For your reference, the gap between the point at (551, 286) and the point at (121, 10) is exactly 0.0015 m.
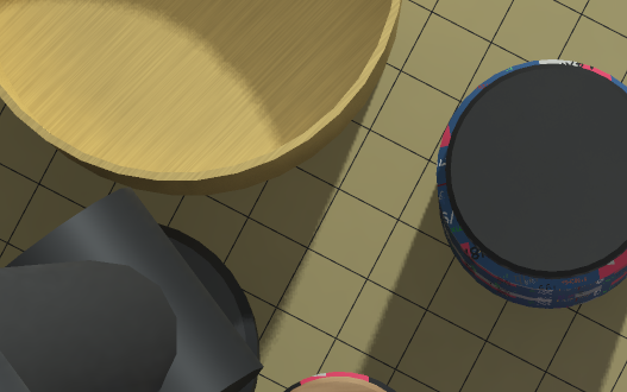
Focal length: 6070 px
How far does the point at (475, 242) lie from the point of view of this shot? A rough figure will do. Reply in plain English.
Maybe 2.2 m.
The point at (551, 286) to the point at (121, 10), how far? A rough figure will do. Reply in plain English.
It looks closer to 0.2 m, so I'd double-check that 0.0015 m.
